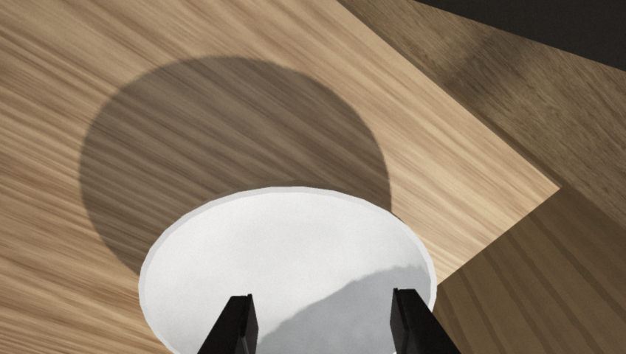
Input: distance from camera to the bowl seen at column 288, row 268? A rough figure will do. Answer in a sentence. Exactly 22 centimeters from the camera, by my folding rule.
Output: Seen from the camera, the bowl seen at column 288, row 268 lies at a depth of 22 centimeters.
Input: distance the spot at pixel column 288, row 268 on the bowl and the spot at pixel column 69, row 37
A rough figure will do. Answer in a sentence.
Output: From the spot at pixel column 288, row 268 on the bowl to the spot at pixel column 69, row 37 it is 16 centimeters.
